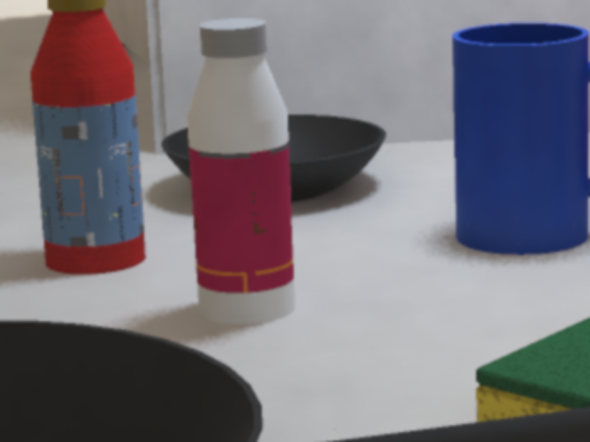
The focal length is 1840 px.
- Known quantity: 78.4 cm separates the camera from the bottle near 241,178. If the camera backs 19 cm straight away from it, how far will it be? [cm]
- 97.4 cm
